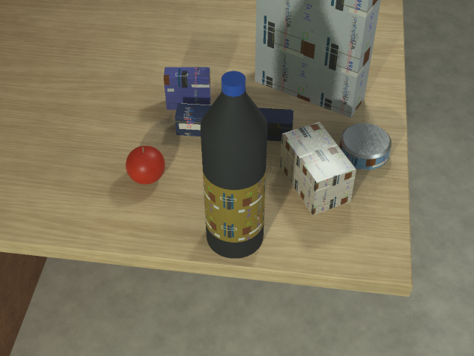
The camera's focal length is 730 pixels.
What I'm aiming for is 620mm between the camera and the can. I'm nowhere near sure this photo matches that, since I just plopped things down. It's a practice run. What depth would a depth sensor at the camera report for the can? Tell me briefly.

Its depth is about 1202mm.

